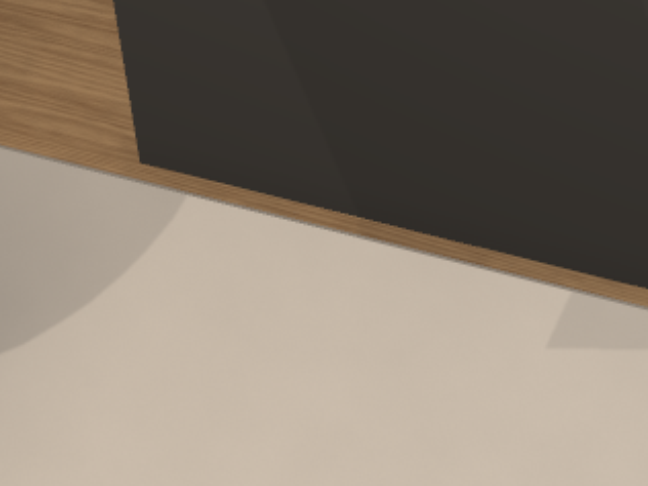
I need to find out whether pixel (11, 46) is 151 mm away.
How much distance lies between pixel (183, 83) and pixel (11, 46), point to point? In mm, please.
313 mm
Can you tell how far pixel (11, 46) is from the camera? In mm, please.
1113 mm
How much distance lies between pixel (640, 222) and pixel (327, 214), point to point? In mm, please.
301 mm
